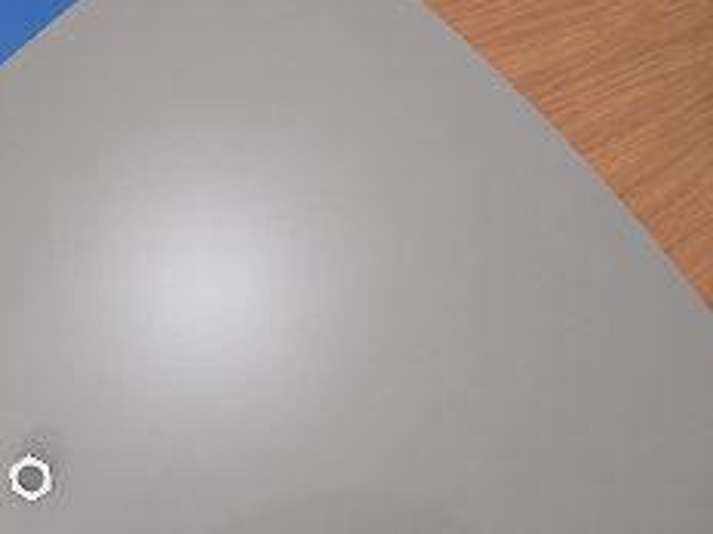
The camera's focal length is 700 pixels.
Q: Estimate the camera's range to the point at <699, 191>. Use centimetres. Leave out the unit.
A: 31.8
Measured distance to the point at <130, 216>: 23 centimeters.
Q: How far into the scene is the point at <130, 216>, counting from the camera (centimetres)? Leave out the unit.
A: 23
